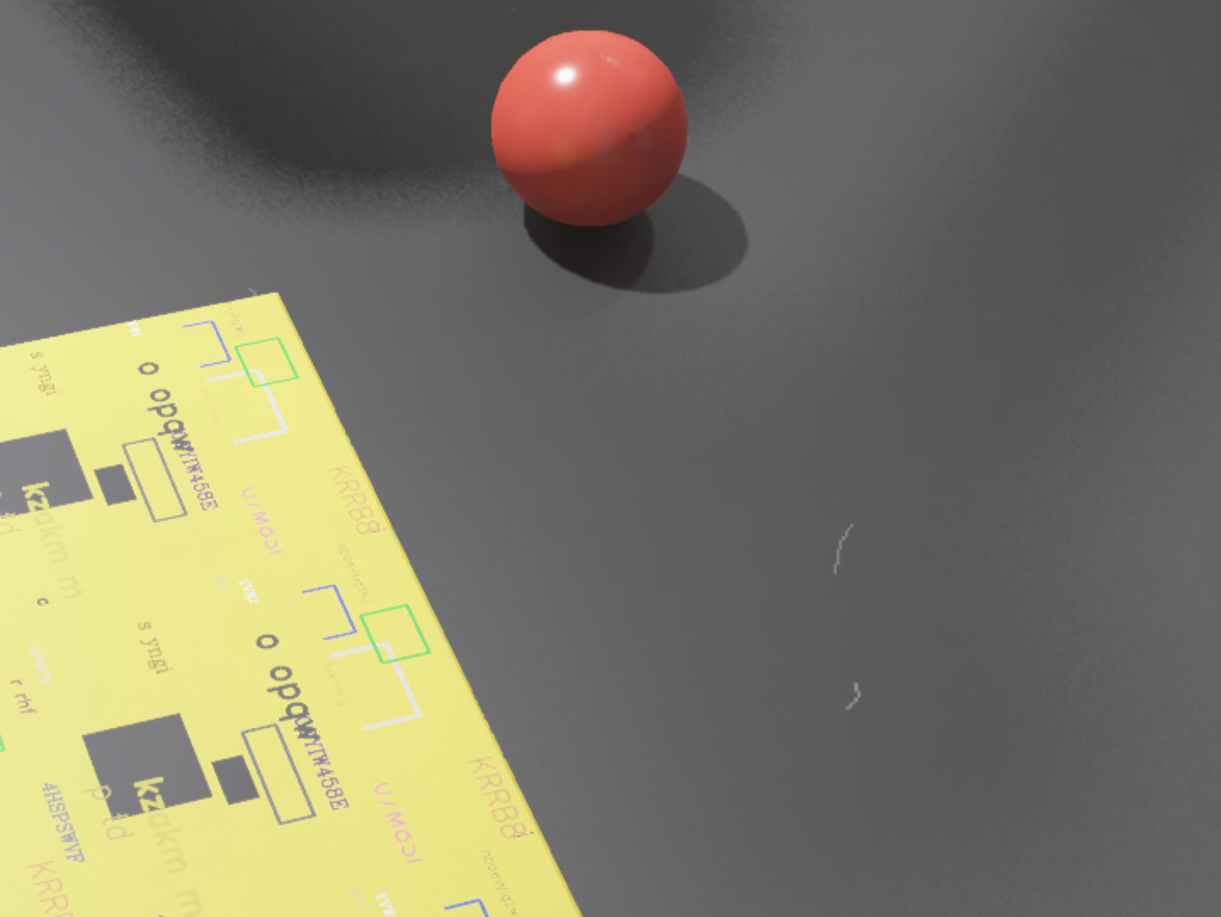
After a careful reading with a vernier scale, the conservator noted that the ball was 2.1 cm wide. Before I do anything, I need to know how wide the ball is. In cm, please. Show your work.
Physical span: about 2.1 cm (as stated)
There's nothing to calculate: the width is 2.1 cm.
